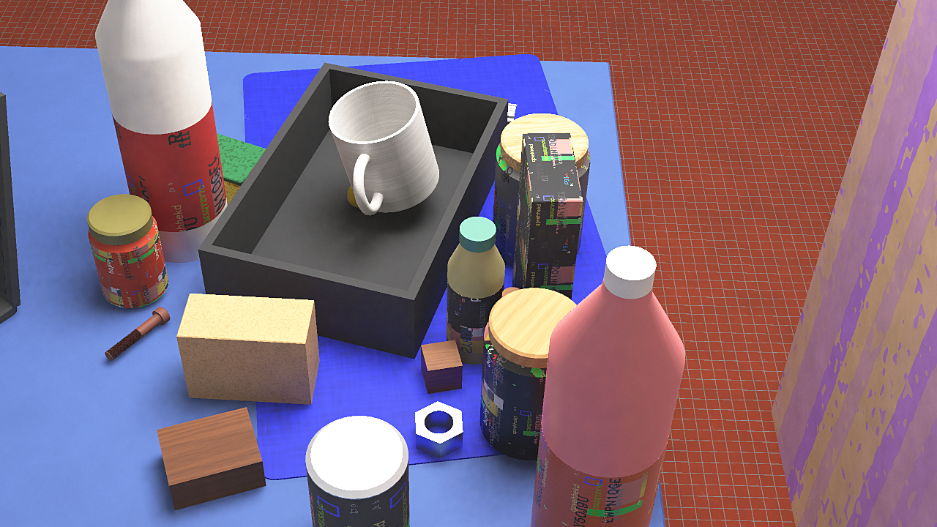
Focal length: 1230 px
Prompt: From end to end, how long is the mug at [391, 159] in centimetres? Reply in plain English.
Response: Around 12.5 cm, longest side.

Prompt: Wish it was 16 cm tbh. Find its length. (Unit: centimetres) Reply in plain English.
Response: It's about 12.5 cm long.

